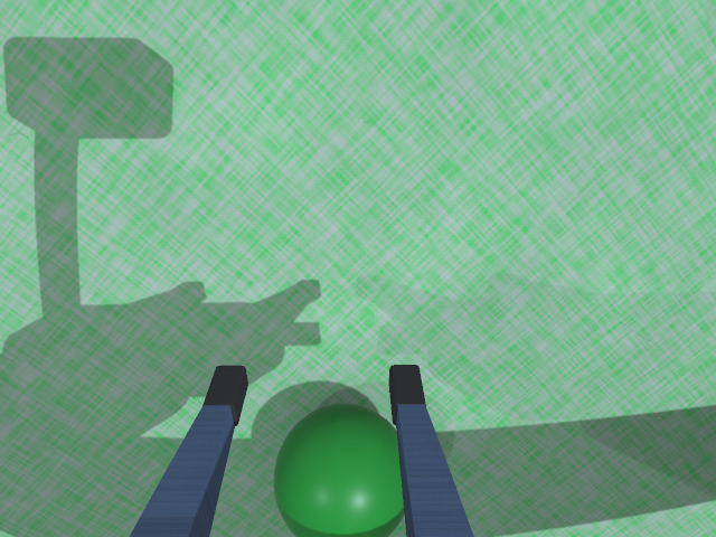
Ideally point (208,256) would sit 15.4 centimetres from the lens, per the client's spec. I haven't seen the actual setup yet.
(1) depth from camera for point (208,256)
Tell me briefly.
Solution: The camera sees point (208,256) at a depth of 21.3 centimetres.
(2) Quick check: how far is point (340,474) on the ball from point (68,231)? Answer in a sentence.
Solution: Between point (340,474) on the ball and point (68,231), the distance is 16.4 centimetres.
